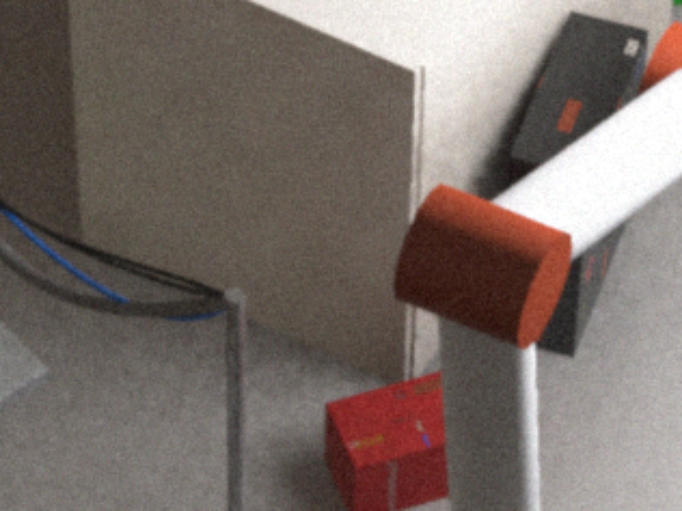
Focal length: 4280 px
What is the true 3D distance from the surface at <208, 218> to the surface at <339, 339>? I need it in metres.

0.14

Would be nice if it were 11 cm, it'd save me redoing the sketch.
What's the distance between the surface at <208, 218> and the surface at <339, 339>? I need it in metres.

0.14

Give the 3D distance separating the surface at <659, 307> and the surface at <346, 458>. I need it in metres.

0.31

